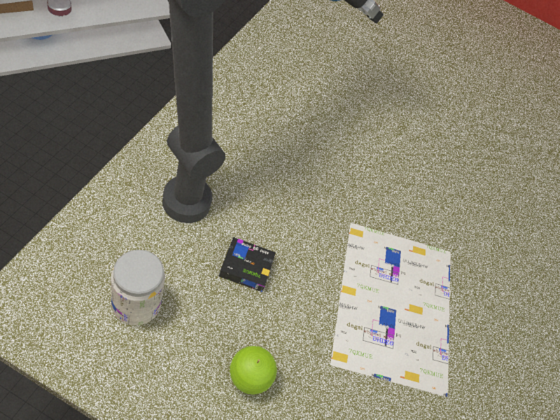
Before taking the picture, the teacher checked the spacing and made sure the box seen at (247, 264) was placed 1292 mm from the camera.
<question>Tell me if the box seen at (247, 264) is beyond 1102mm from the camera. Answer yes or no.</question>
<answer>yes</answer>
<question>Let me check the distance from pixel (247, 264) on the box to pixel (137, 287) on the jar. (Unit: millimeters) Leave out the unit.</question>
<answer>281</answer>
